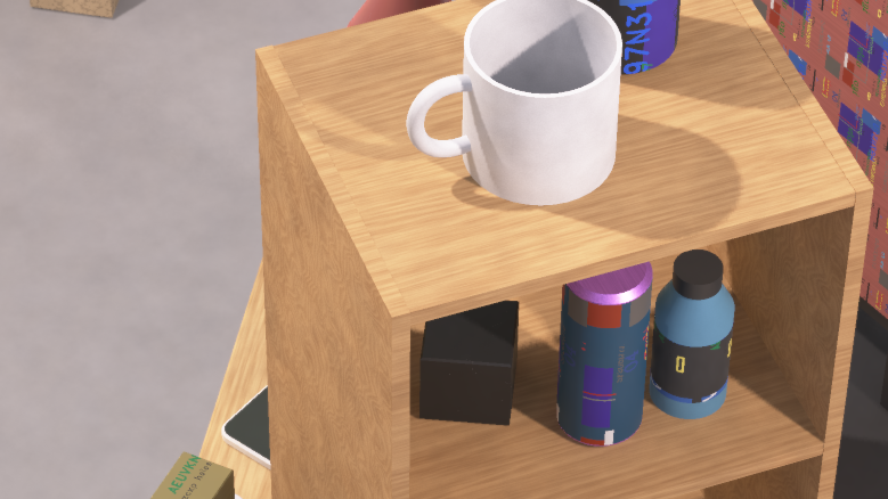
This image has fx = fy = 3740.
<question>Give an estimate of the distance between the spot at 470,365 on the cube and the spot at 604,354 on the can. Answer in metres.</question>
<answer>0.09 metres</answer>
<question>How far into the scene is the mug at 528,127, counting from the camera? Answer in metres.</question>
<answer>2.09 metres</answer>
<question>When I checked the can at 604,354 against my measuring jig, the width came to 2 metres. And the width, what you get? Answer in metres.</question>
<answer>I think there's been a mix-up: it looks like 0.05 metres, not 2 metres.</answer>
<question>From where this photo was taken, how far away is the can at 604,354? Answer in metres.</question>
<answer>2.23 metres</answer>
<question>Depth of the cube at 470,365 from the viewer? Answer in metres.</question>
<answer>2.27 metres</answer>
